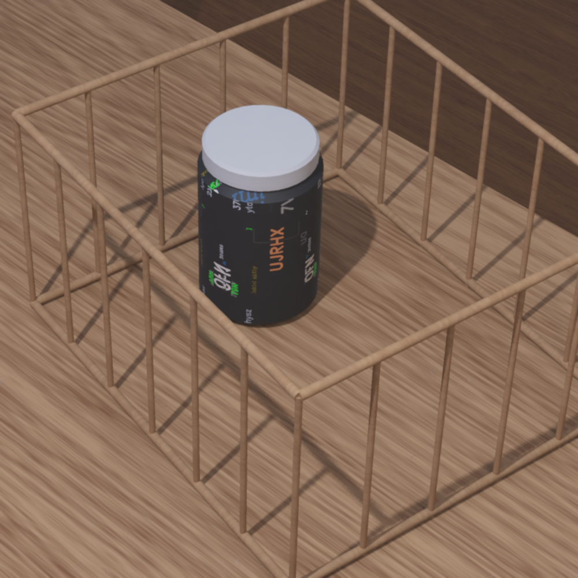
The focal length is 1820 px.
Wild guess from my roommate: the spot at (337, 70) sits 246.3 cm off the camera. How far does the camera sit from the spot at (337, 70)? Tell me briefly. Roughly 295.2 cm.
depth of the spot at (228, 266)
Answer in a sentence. I'd estimate 113.8 cm.
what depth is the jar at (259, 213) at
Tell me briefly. Depth: 110.3 cm.
